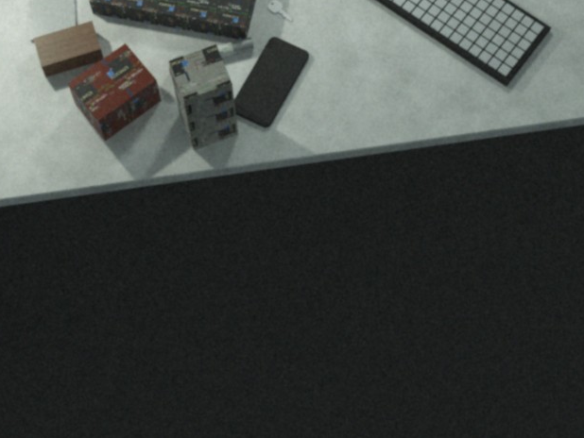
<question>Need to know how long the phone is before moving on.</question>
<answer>0.5 feet.</answer>
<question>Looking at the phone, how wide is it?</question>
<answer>0.2 feet.</answer>
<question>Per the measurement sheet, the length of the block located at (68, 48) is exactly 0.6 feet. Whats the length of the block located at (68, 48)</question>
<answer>0.6 feet.</answer>
